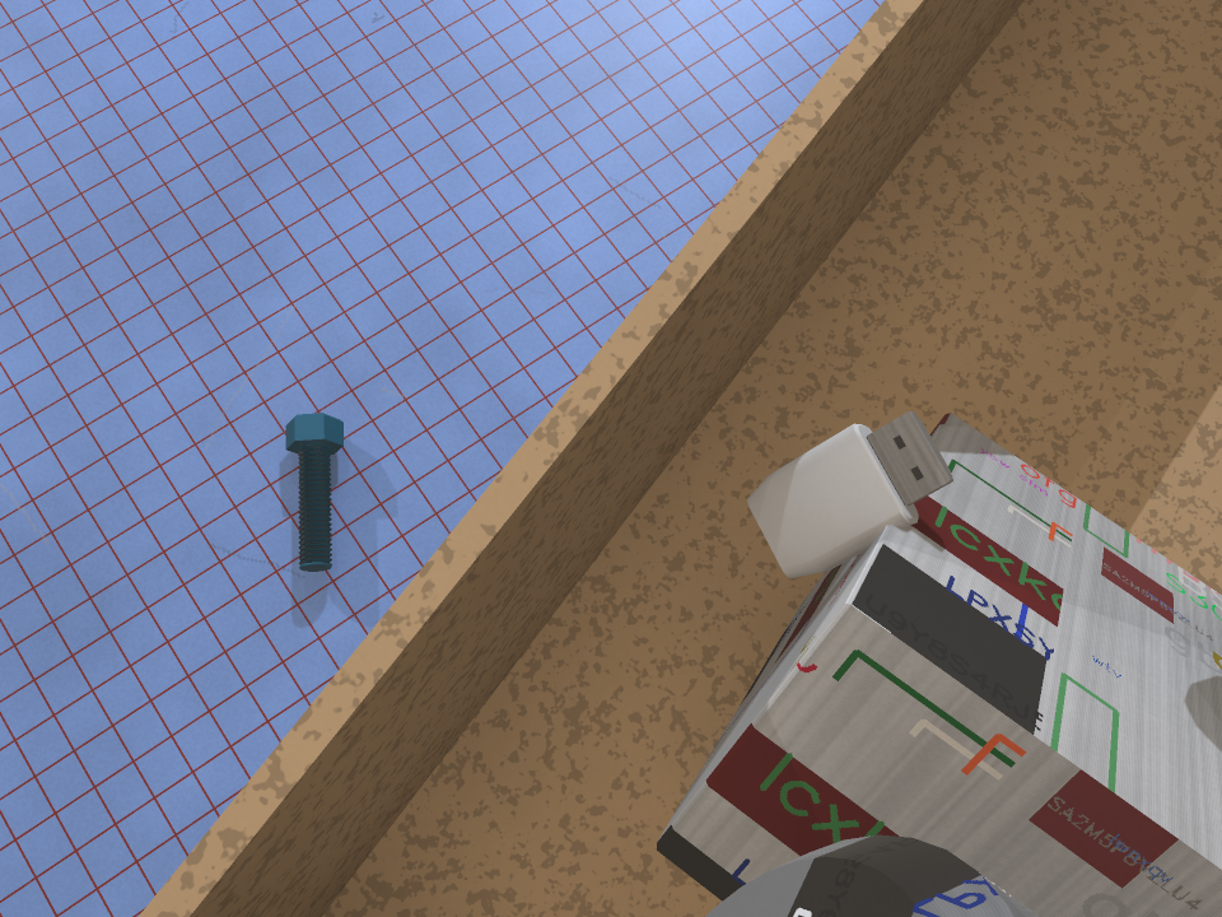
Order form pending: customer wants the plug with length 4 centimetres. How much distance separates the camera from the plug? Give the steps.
Physical span ≈ 3.4 cm
Opposite edges: (766, 539), (934, 445)
Span in the image = √((934 − 766)² + (539 − 445)²) = 193 px
Focal length ≈ 1170 px
Distance from the camera = focal length × physical span ÷ span in the image = 1170 × 3.4 ÷ 193 = 20.6 cm
